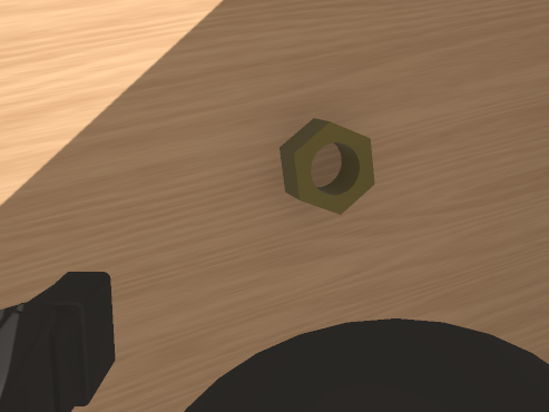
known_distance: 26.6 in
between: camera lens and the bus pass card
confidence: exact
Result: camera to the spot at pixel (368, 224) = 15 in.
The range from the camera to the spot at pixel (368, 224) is 15 in.
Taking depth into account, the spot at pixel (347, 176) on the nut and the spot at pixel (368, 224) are 1.6 in apart.
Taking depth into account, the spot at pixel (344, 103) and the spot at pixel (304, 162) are 2 in apart.
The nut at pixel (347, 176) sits 14 in from the camera.
